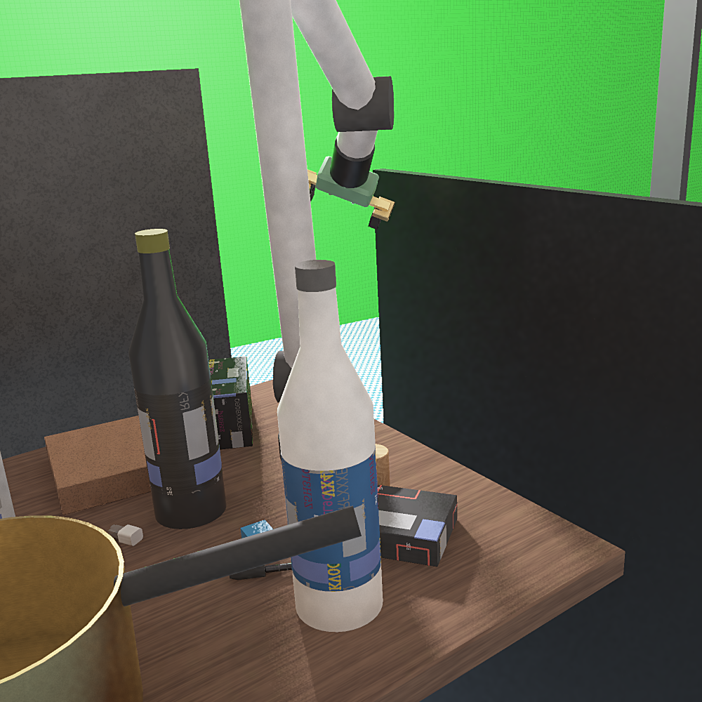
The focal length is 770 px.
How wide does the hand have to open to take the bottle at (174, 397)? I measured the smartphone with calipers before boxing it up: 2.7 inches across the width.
about 2.9 inches
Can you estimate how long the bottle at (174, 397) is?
about 12 inches
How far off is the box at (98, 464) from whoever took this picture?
about 34.3 inches
